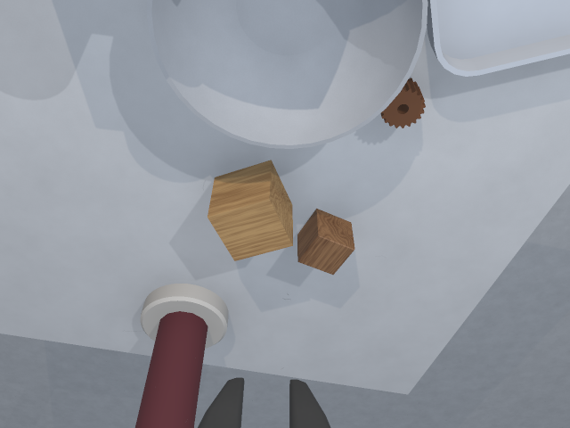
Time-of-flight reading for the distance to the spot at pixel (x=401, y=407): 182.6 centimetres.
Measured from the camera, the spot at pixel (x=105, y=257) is 37.3 centimetres away.
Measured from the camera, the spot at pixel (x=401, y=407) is 182.6 centimetres away.
